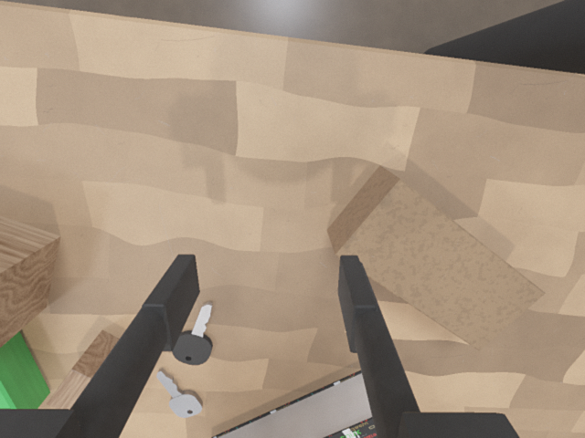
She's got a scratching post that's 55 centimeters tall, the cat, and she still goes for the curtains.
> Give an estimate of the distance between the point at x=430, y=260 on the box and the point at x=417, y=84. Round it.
8 centimeters
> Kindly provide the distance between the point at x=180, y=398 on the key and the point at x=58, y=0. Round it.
88 centimeters
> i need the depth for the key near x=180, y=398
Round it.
21 centimeters
